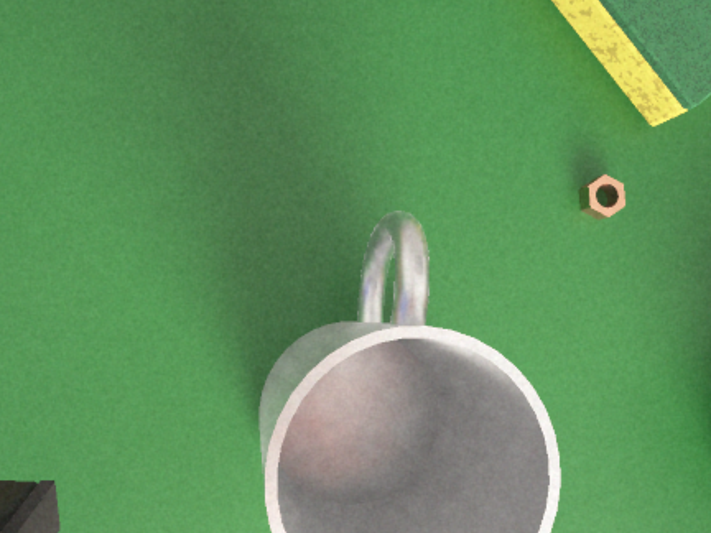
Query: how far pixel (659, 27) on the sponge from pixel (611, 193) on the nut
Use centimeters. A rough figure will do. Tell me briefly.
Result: About 7 cm apart.
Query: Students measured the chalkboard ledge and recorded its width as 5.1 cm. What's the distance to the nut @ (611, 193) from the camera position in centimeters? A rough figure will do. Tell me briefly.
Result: Roughly 27 cm.
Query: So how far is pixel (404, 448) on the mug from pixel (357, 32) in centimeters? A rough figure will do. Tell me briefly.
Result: About 18 cm apart.
